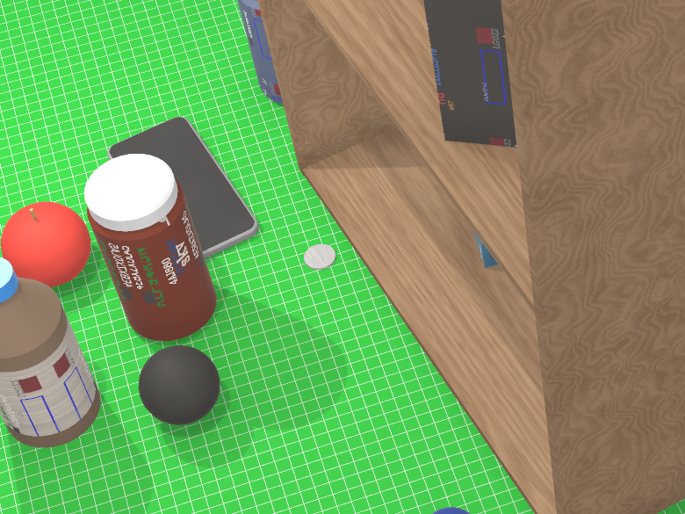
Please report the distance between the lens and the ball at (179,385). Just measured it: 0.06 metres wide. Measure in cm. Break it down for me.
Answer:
Real size ~ 6.0 cm (your figure)
Edges: (151, 413), (207, 357)
Size in the image = sqrt((207 - 151)**2 + (413 - 357)**2) = 79 px
Focal length ~ 1880 px
Distance = focal length * real size / size in the image = 1880 * 6.0 / 79 = 142.8 cm
